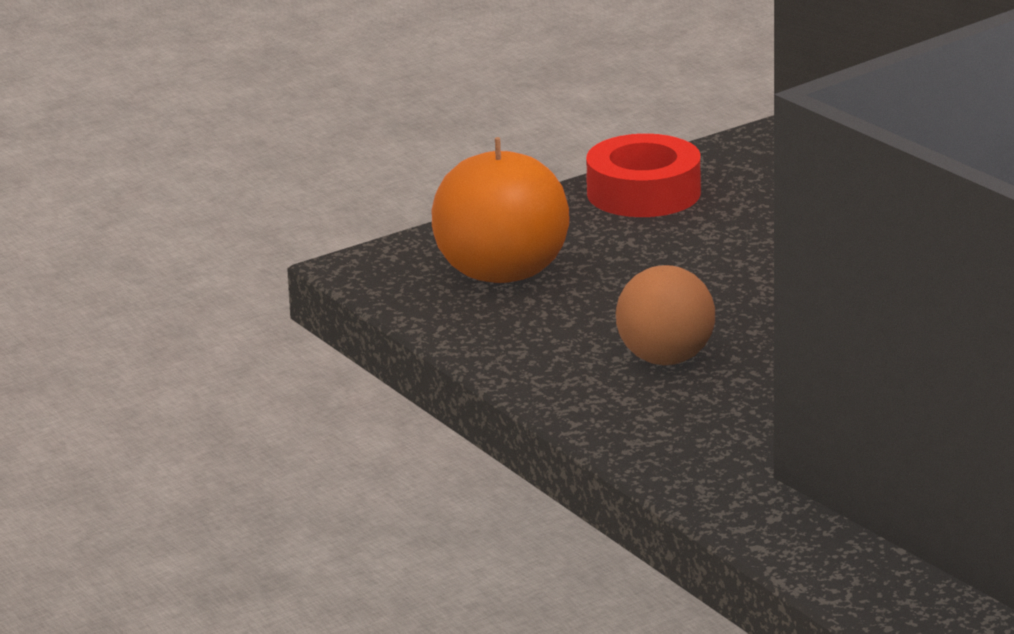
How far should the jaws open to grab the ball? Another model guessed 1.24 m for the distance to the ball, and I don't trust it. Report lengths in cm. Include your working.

Distance from the camera: about 162.6 cm
Endpoints: (616, 315), (714, 315)
Span in the image = 714 - 616 = 98 px
Focal length: about 3800 px
True span = distance from the camera * span in the image / focal length = 162.6 * 98 / 3800 = 4.2 cm
